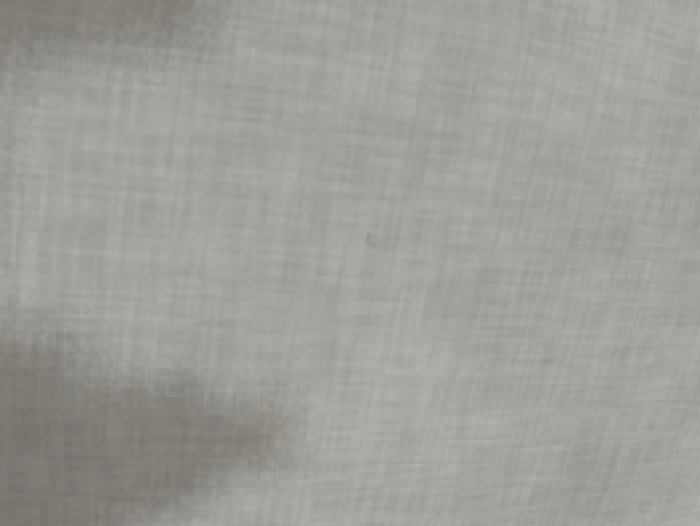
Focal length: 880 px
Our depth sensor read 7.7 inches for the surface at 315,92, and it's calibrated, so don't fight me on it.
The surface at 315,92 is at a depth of 7.7 inches.
